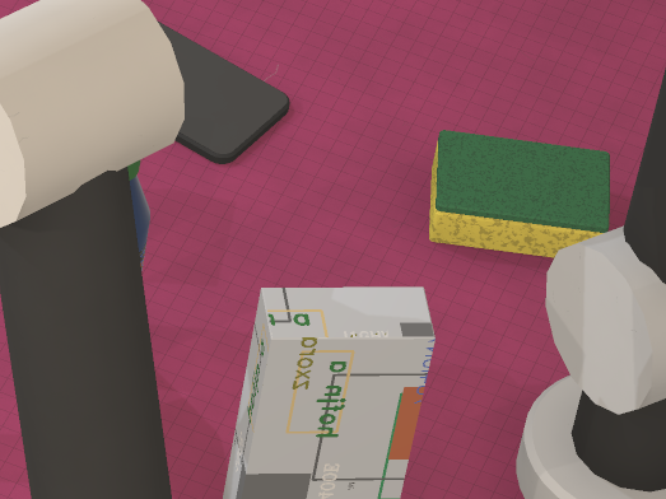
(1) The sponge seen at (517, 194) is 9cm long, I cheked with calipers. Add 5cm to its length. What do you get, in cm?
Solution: 14cm
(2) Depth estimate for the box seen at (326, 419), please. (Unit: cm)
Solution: 224cm
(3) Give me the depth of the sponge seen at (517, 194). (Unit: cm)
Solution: 246cm
